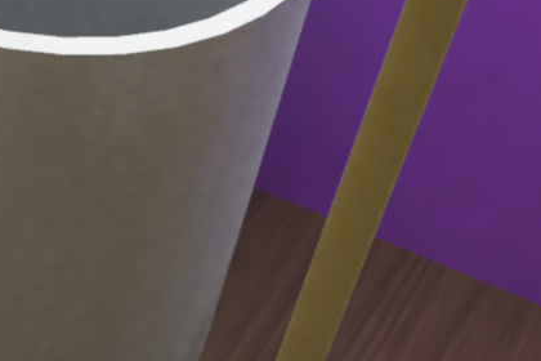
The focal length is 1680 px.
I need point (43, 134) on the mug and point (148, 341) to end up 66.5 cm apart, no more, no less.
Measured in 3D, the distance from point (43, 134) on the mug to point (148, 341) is 5.4 cm.
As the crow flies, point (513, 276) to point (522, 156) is 2.8 cm.
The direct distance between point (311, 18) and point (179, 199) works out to 6.9 cm.
